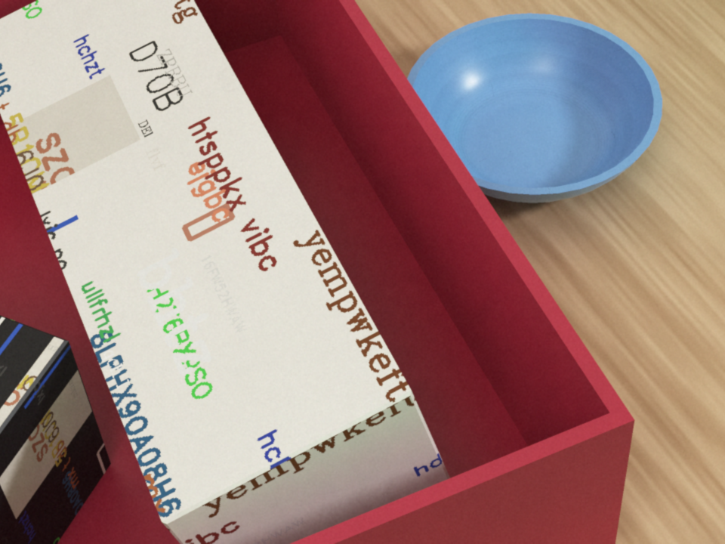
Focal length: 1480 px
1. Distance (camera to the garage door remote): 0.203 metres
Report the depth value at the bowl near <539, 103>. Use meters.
0.548 metres
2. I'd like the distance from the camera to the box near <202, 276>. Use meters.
0.408 metres
